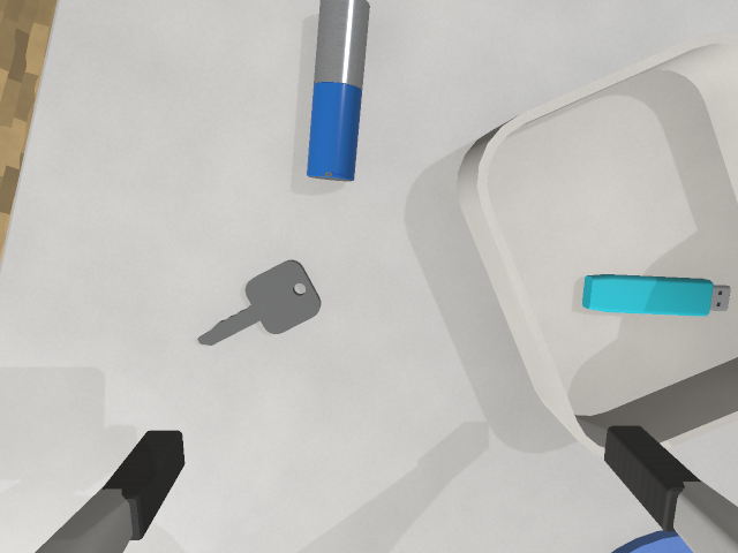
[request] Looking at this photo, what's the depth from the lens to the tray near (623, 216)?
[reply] 16cm
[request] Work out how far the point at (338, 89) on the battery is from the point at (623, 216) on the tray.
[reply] 10cm
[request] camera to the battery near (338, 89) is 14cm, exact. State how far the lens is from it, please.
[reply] 14cm
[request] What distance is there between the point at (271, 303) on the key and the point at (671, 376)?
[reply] 13cm
